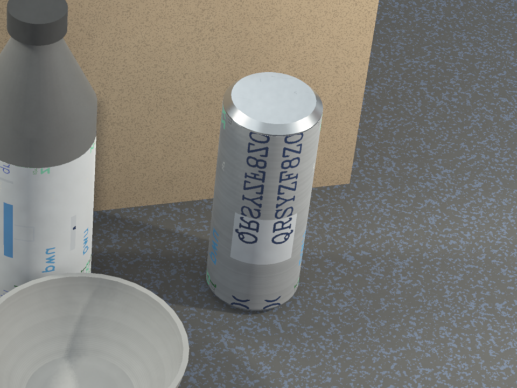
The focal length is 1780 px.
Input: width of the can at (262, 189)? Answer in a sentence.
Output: It's about 0.052m across.
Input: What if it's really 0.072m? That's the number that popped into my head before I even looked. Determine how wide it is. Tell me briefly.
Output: About 0.052m across.
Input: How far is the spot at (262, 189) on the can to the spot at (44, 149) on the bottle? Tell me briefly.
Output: Straight line: 0.121m.
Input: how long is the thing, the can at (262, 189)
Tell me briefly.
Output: Somewhere around 0.139m.
